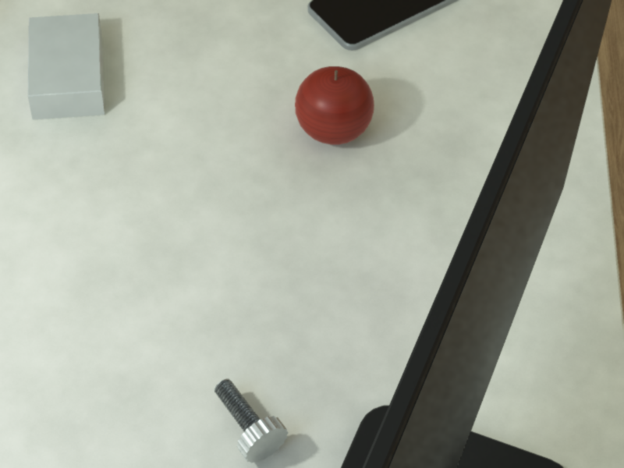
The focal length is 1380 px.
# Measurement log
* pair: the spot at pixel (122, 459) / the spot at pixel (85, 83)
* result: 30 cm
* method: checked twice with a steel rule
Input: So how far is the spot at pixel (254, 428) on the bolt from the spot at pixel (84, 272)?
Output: 18.3 cm
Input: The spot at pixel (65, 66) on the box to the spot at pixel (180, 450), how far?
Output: 32.1 cm
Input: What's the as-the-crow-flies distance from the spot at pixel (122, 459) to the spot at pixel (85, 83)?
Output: 30 cm
